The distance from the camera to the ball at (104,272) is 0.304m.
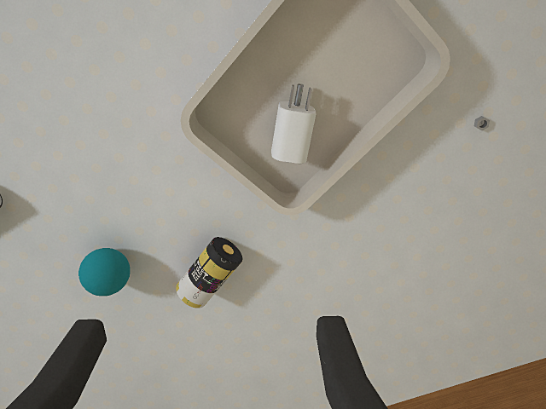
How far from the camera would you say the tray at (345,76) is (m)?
That's 0.275m.
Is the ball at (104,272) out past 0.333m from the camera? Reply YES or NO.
NO
